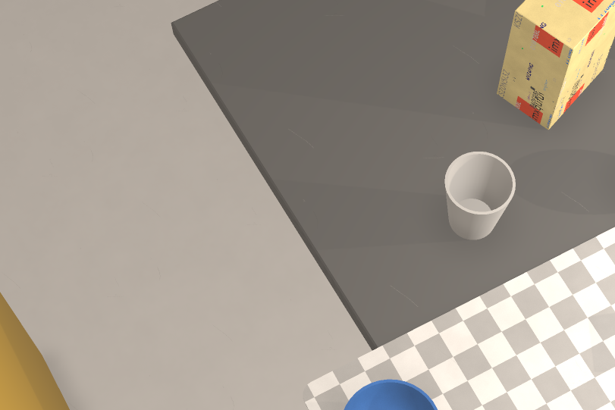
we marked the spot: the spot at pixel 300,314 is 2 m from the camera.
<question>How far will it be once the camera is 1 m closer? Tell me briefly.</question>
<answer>Going by the figure you gave, it's 1 m.</answer>
